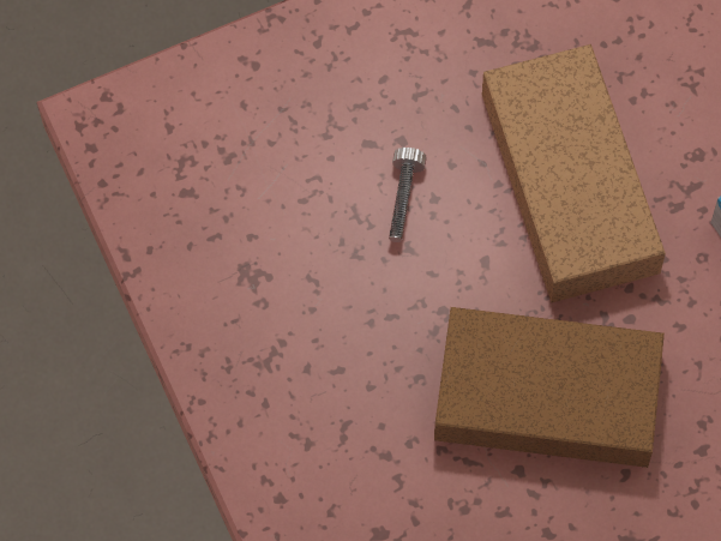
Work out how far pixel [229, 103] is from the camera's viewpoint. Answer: 1108 millimeters
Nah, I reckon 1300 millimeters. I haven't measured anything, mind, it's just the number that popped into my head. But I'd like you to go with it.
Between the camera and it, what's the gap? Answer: 1108 millimeters
